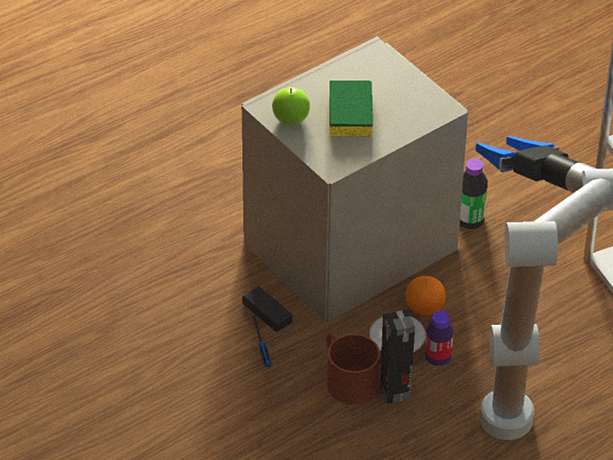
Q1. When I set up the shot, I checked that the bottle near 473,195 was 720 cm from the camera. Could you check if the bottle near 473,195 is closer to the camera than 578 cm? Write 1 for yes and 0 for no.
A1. 0

